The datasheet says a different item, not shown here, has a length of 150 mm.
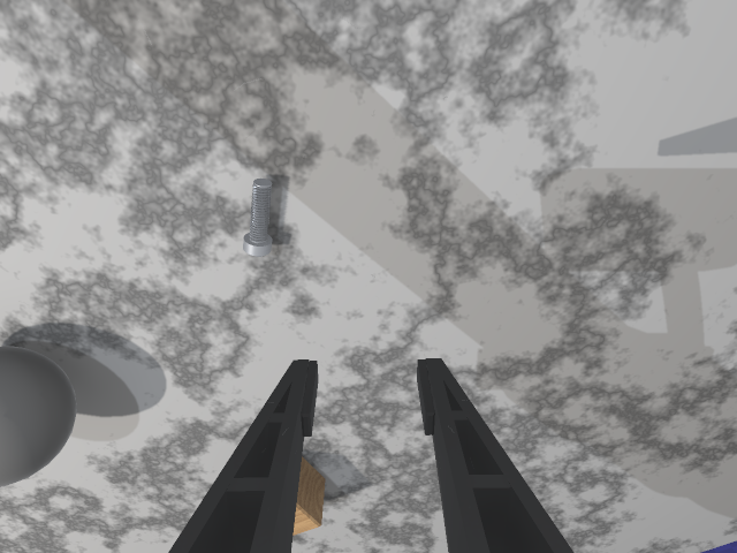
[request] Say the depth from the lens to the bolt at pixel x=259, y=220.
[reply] 231 mm
